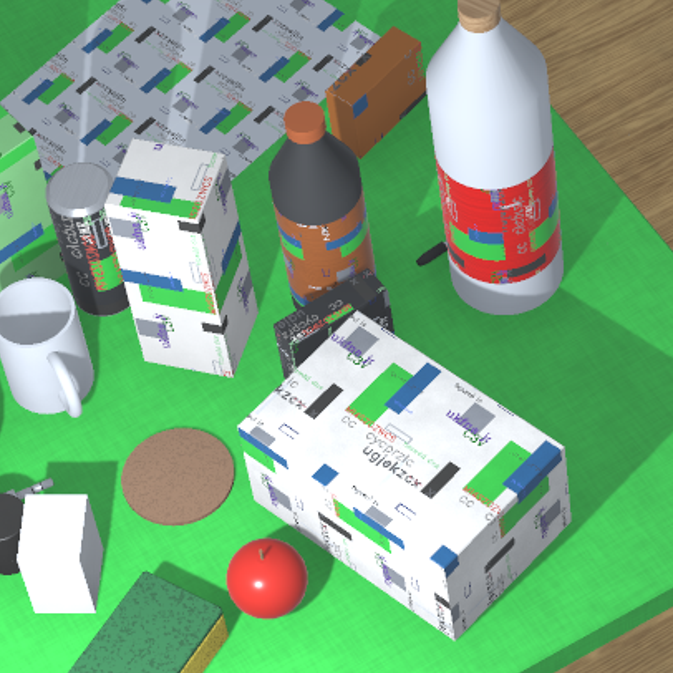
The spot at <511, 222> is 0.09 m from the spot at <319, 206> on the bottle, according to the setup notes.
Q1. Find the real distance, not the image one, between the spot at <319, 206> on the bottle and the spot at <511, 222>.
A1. 0.09 m.

